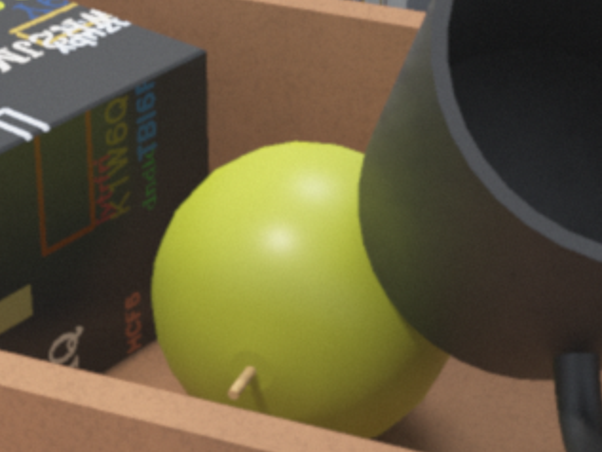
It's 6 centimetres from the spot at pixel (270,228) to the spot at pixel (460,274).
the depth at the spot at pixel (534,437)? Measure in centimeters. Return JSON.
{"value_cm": 44}
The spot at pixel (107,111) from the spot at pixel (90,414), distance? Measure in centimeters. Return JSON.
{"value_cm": 11}
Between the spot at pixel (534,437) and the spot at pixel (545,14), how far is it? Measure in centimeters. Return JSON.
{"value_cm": 10}
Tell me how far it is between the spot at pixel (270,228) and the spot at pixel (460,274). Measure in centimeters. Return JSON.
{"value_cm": 6}
